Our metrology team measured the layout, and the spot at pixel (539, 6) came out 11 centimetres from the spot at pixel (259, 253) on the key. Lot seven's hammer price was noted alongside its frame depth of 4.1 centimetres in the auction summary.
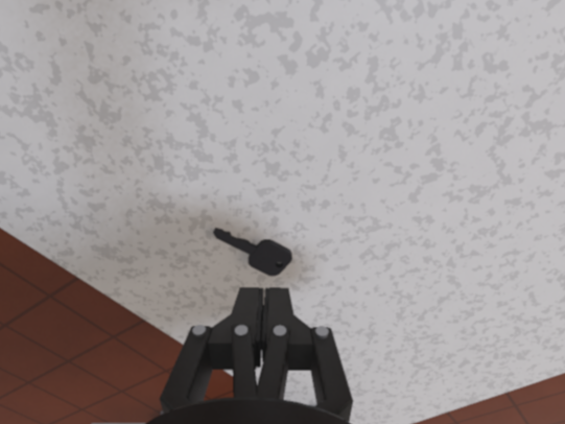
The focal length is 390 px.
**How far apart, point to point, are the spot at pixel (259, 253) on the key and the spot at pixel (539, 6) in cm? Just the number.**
11

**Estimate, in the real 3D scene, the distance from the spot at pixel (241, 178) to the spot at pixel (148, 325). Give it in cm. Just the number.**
9.3

